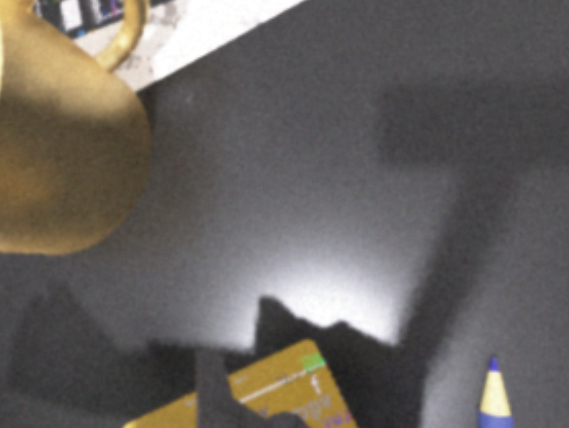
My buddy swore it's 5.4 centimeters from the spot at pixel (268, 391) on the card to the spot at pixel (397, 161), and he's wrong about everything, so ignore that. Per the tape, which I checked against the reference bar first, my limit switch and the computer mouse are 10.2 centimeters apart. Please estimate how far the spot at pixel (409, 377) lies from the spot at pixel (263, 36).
Roughly 14.4 centimeters.
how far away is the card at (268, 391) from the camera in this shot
Roughly 22 centimeters.
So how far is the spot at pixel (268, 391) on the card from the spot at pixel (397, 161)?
Roughly 10 centimeters.
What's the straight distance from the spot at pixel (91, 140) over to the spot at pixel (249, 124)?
Roughly 7.2 centimeters.
